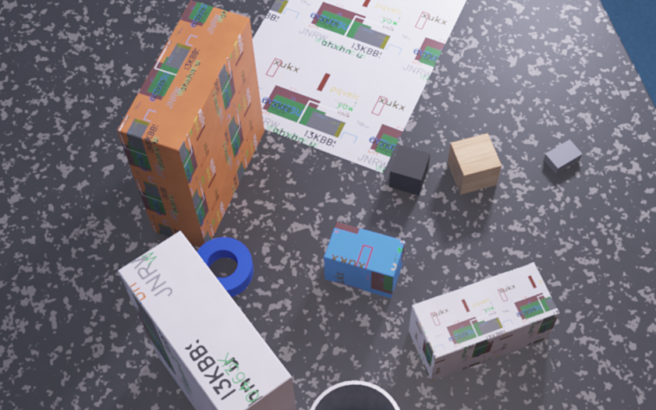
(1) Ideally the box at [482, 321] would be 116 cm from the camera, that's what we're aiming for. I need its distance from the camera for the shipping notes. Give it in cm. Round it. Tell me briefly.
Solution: It's about 99 cm away.
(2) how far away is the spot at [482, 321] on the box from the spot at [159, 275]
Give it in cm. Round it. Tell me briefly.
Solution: About 31 cm.
